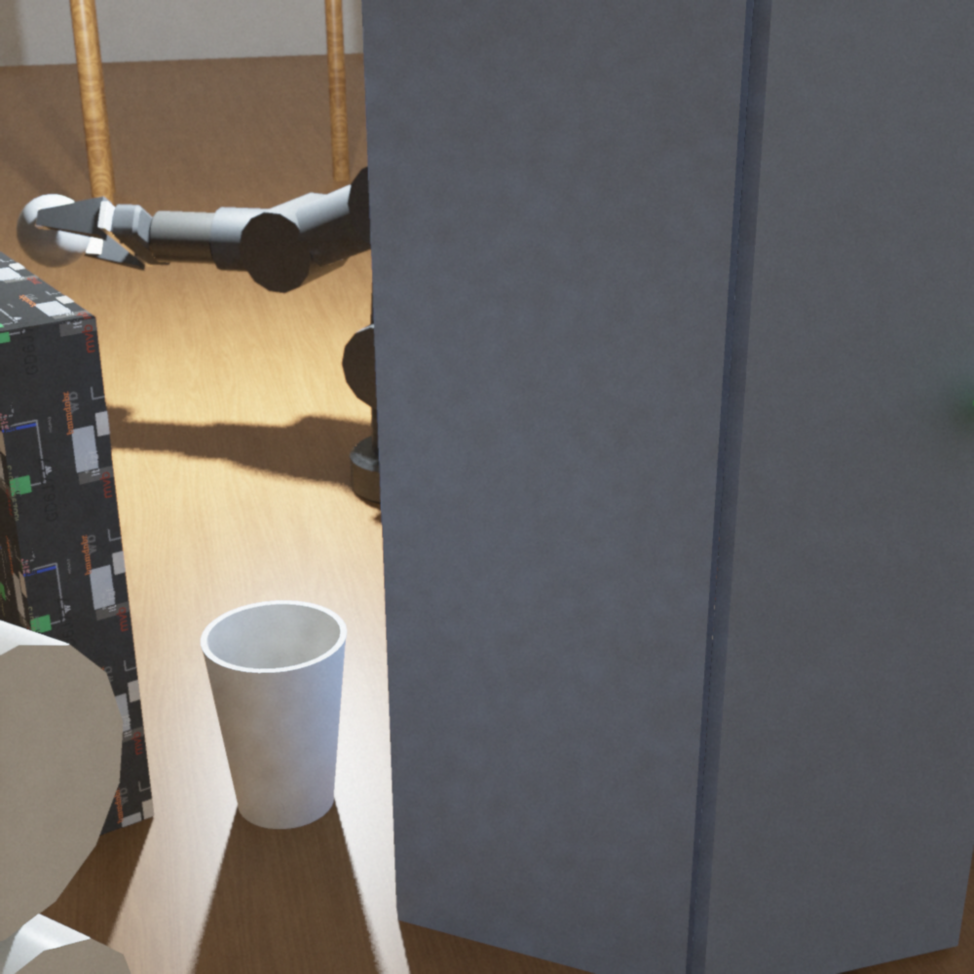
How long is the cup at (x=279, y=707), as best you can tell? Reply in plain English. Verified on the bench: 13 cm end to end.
It's 13 cm long.
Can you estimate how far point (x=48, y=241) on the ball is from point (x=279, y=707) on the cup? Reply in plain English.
68.6 cm
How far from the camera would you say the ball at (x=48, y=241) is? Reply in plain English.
That's 132.2 cm.
